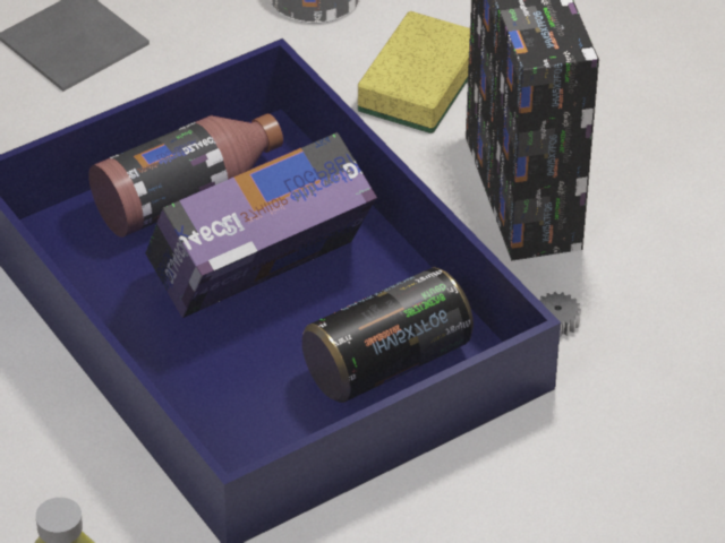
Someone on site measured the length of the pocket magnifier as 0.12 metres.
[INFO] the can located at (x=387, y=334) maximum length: 0.13 metres
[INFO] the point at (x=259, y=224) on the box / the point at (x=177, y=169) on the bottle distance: 0.12 metres
